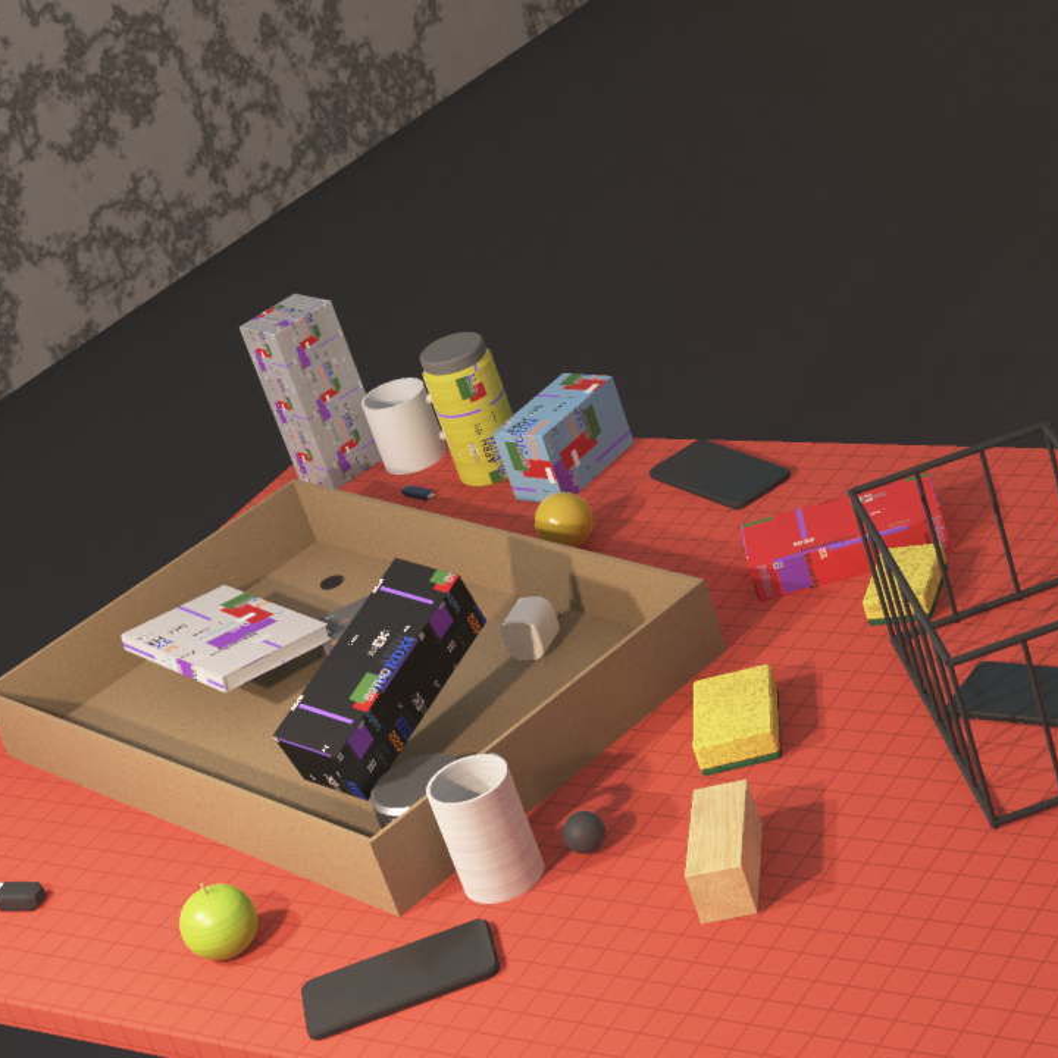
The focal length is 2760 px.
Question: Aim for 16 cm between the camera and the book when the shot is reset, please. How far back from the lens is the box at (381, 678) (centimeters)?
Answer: about 233 cm

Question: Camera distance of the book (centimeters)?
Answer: about 259 cm

